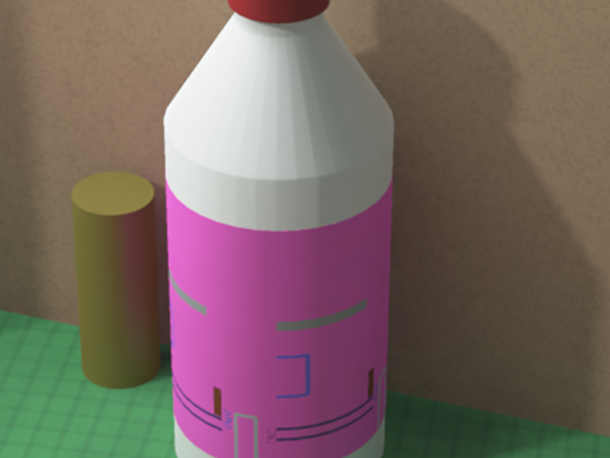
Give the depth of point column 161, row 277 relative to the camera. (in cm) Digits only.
77.6
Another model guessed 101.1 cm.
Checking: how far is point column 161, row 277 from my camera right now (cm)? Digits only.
77.6
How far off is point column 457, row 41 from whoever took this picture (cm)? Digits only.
69
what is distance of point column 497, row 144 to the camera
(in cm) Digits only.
70.4
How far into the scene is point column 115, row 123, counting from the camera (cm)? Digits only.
74.8
